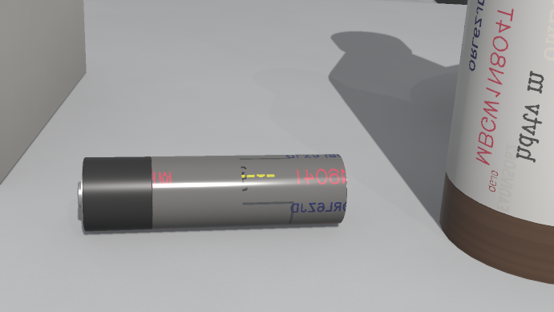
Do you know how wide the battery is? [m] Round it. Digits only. 0.02
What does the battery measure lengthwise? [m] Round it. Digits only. 0.07
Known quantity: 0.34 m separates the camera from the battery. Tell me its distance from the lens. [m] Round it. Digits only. 0.34
